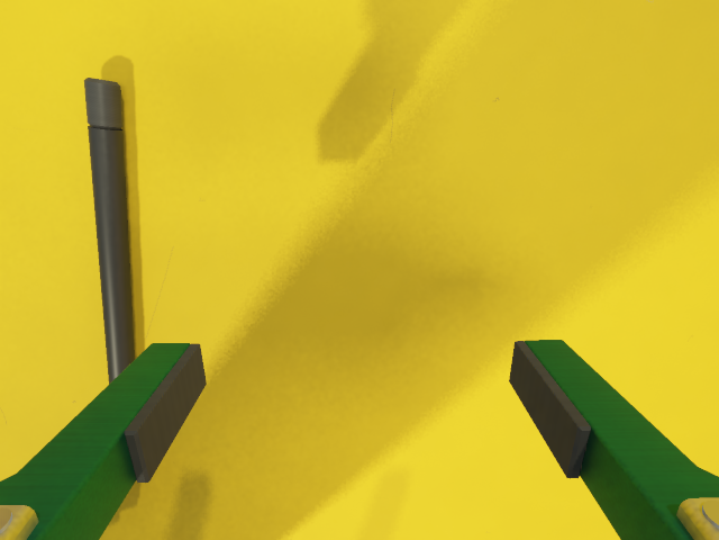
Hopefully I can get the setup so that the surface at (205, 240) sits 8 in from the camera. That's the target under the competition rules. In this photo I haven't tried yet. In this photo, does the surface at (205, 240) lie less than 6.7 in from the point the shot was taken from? Yep
